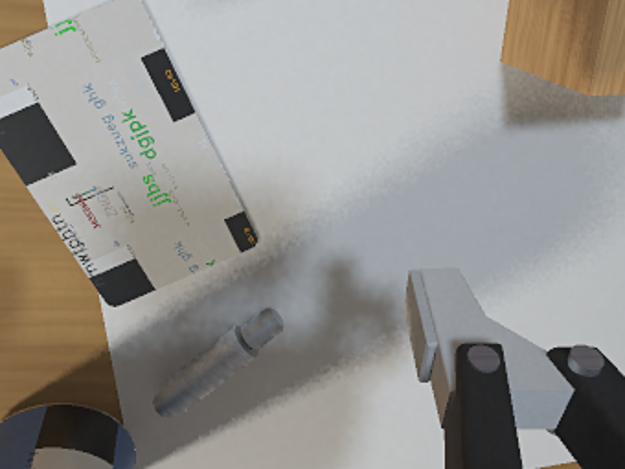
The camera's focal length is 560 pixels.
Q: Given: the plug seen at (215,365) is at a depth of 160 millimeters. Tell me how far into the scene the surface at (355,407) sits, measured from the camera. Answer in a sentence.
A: Along the camera's viewing axis, the surface at (355,407) is 193 millimeters out.
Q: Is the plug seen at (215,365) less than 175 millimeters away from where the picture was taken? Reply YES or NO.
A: YES.
